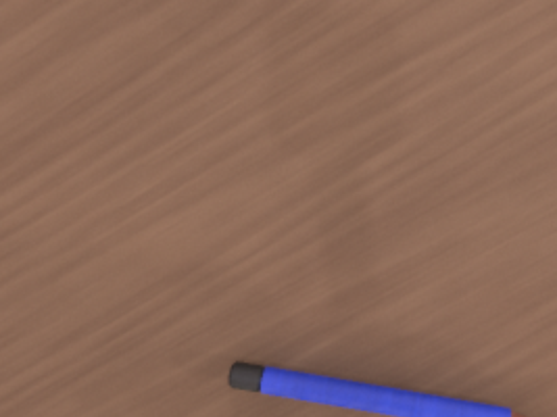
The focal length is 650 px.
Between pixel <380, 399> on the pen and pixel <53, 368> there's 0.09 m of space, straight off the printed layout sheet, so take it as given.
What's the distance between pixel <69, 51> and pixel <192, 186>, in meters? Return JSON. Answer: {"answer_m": 0.041}
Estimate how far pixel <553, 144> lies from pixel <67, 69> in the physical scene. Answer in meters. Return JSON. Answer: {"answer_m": 0.118}
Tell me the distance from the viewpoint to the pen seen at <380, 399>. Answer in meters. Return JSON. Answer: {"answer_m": 0.165}
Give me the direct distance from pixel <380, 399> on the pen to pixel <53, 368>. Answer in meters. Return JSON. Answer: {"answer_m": 0.09}
